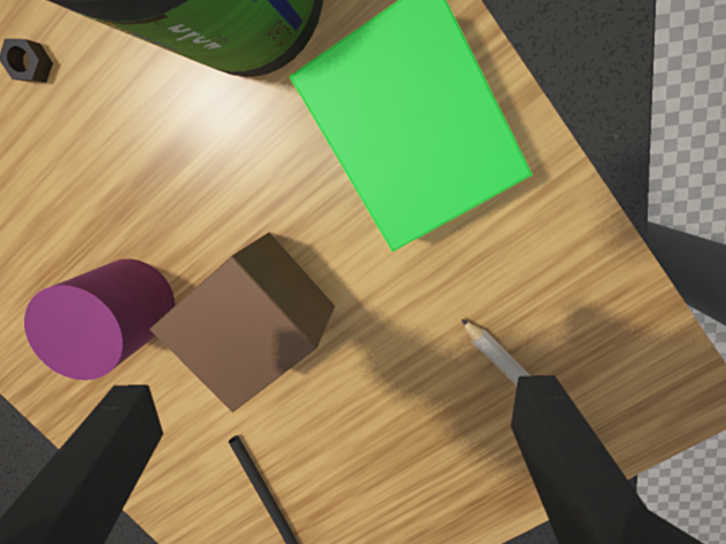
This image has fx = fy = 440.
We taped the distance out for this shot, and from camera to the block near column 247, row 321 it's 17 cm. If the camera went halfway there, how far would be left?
Going by the figure you gave, it's 8.5 cm.
